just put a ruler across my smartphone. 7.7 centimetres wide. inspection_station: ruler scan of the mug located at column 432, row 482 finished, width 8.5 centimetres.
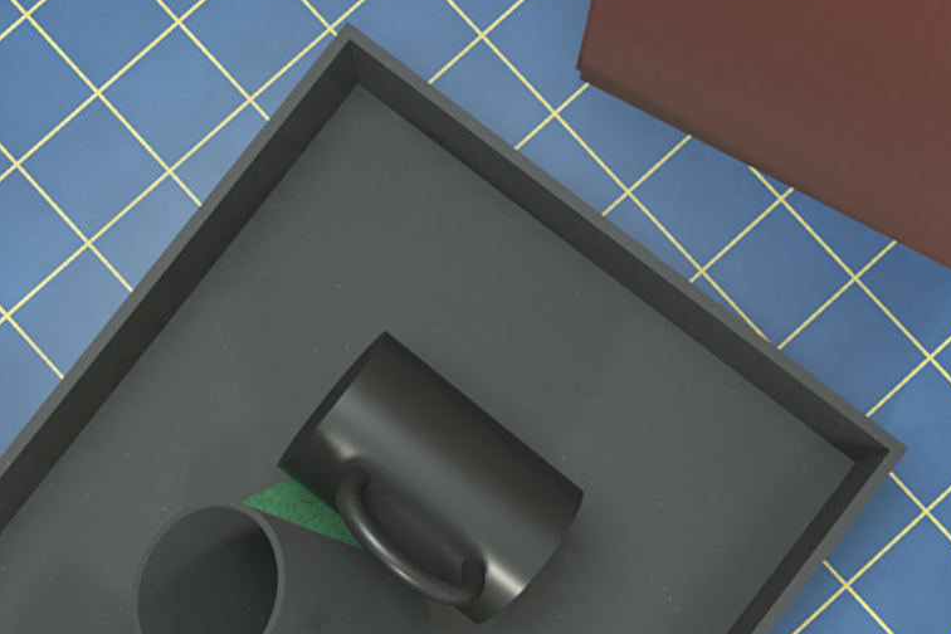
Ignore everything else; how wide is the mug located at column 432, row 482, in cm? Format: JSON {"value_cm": 8.5}
